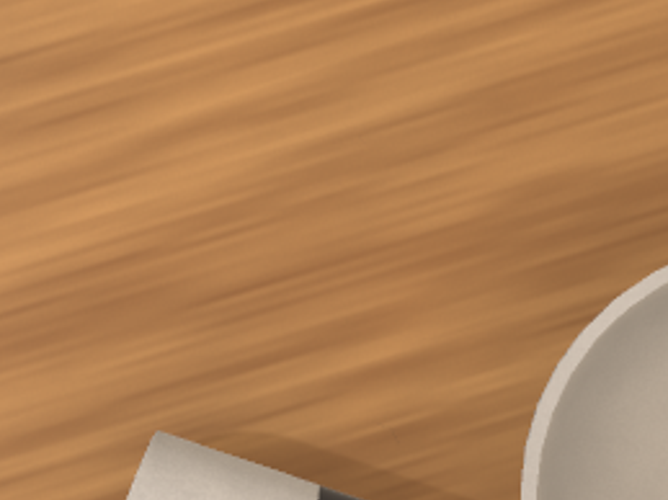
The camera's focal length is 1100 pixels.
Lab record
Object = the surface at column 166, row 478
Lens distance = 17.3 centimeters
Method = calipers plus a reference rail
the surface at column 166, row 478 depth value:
17.3 centimeters
